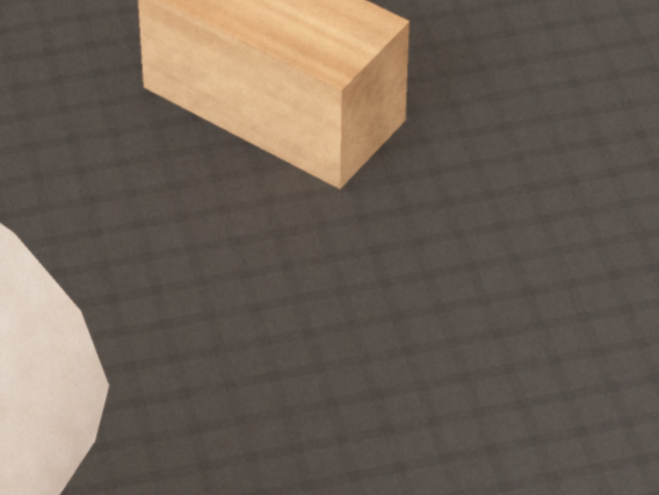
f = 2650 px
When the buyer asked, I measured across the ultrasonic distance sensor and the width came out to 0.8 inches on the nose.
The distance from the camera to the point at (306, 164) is 25.7 inches.
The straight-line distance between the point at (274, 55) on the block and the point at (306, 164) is 1.3 inches.
